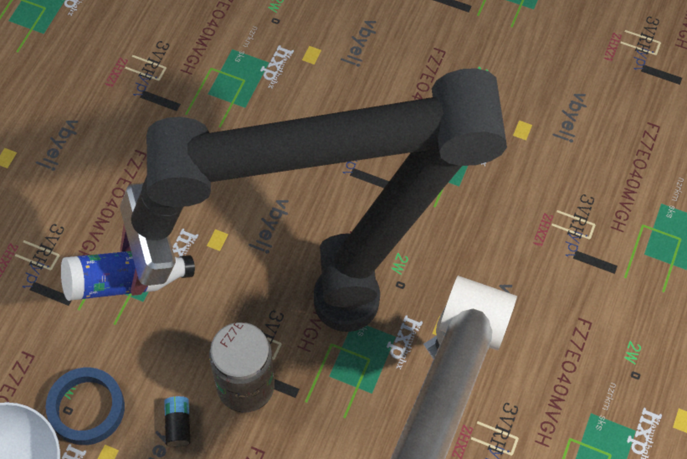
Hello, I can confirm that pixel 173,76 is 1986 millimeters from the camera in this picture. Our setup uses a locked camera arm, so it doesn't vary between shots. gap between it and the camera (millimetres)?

1986 millimeters

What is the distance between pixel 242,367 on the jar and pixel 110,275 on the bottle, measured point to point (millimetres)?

Approx. 218 millimeters

